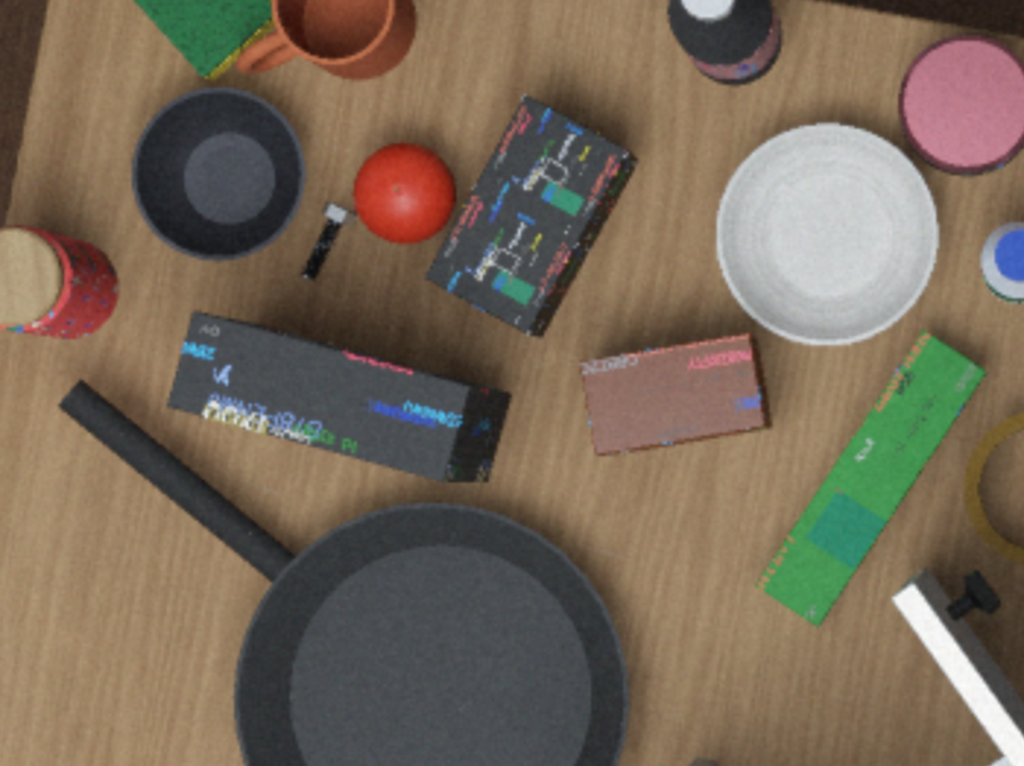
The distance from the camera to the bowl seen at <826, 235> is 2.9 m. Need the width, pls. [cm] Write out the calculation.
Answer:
Distance from the camera ≈ 290.0 cm, as given
Endpoints: (748, 157), (902, 310)
Size in pixels = √((902 − 748)² + (310 − 157)²) = 217 px
Focal length ≈ 3940 px
Real size = distance from the camera × size in pixels ÷ focal length = 290.0 × 217 ÷ 3940 = 16.0 cm
